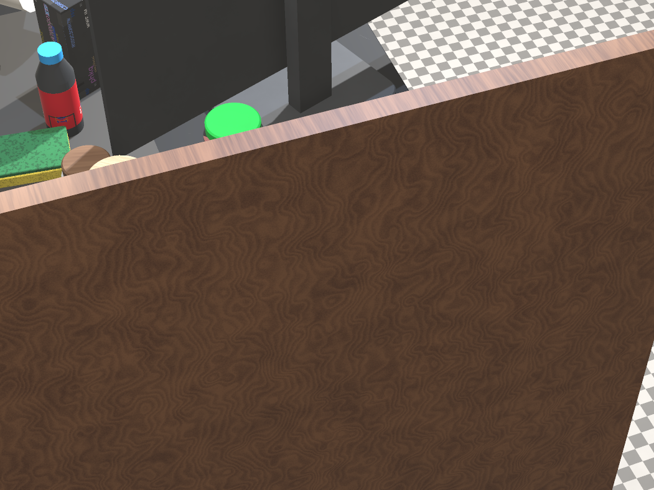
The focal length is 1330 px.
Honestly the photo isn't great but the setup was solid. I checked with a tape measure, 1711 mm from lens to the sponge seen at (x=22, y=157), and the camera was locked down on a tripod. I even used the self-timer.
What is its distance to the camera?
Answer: 1711 mm
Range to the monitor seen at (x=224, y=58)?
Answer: around 1660 mm
